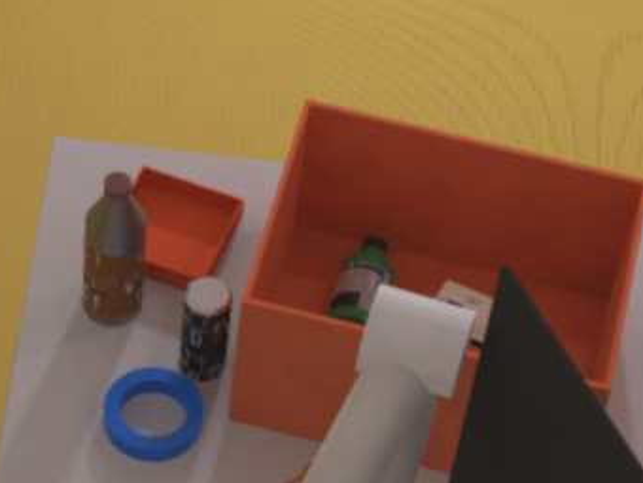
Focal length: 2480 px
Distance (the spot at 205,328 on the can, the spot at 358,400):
0.41 m.
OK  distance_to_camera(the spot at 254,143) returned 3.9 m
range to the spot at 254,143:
3.9 m.
